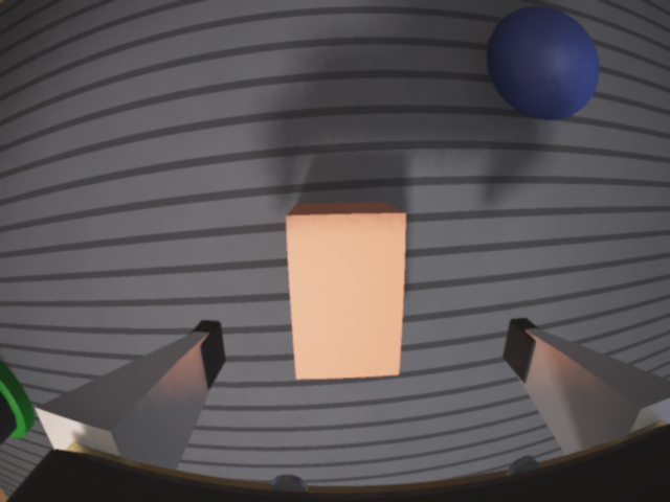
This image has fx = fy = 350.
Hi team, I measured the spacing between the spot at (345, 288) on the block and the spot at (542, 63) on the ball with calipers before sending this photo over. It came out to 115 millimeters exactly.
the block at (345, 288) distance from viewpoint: 122 millimeters
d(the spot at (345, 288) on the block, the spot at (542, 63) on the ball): 115 millimeters
